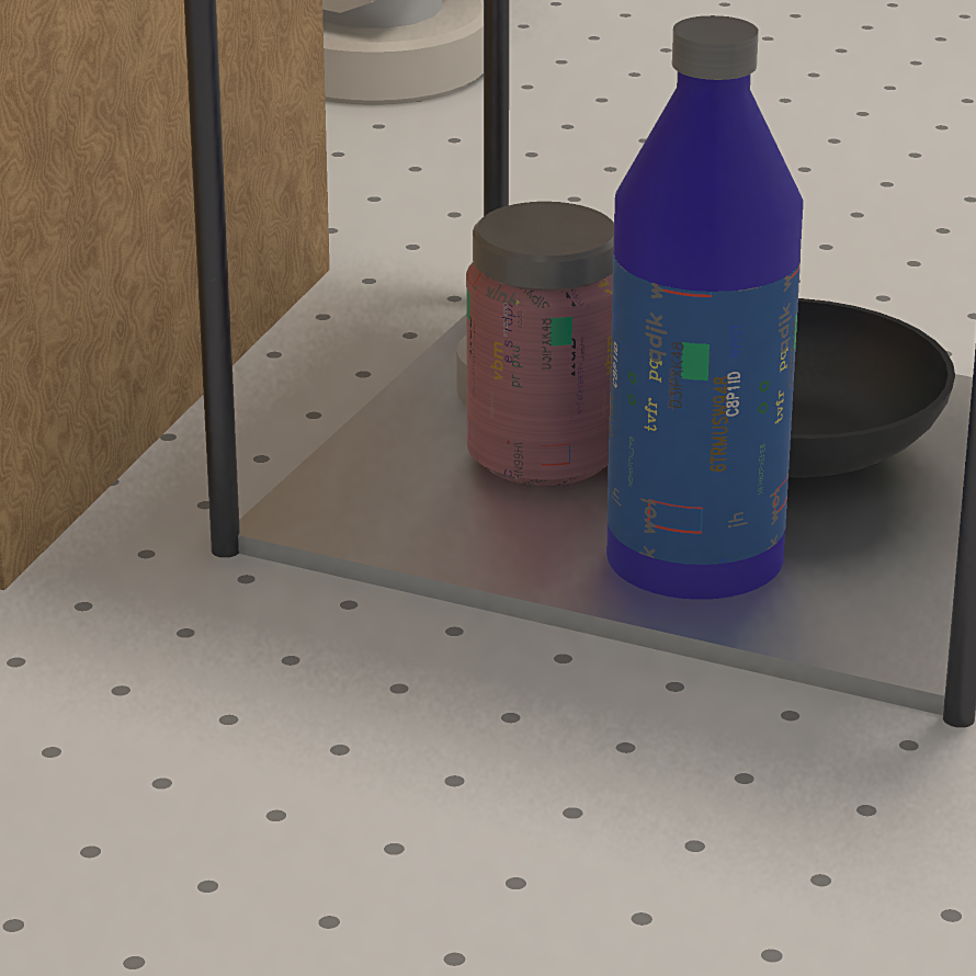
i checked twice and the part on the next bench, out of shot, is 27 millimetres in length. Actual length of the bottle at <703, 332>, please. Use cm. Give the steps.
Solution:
Distance: about 106.3 cm
Edge pixels: (689, 597), (718, 16)
Size in the image = sqrt((718 - 689)^2 + (597 - 16)^2) = 582 px
Focal length: about 2930 px
Real size = distance * size in the image / focal length = 106.3 * 582 / 2930 = 21.1 cm
